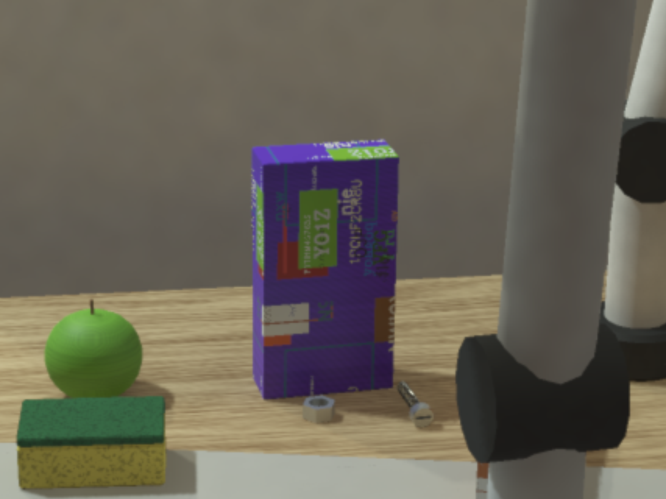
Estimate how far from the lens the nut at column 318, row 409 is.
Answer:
About 1280 mm.
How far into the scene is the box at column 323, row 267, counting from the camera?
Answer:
Looks like 1291 mm.
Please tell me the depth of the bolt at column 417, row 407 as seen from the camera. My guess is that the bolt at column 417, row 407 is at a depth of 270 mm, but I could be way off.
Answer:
The camera is 1274 mm from the bolt at column 417, row 407.
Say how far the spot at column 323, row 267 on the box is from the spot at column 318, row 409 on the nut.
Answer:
approx 93 mm
